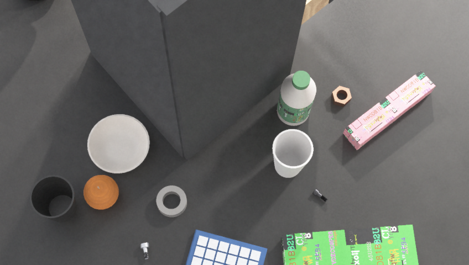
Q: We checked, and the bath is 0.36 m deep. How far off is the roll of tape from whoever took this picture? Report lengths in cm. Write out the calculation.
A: True size ~ 5.3 cm
Opposite edges: (156, 201), (186, 201)
Apparent size = 186 - 156 = 30 px
Focal length ~ 790 px
Depth = focal length * true size / apparent size = 790 * 5.3 / 30 = 139.6 cm
